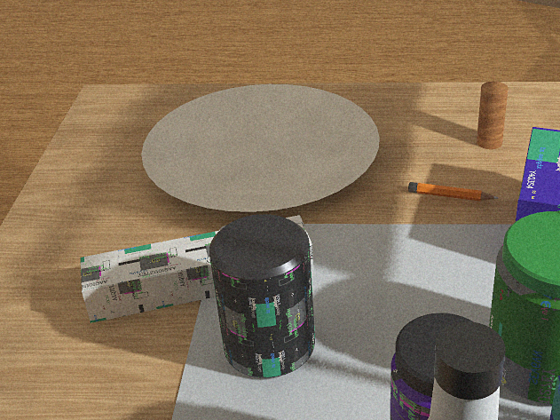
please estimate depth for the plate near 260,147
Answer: about 910 millimeters
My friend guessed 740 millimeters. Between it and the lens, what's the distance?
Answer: about 910 millimeters
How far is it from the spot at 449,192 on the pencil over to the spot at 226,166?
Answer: about 238 millimeters
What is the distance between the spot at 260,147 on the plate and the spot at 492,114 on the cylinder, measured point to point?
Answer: about 254 millimeters
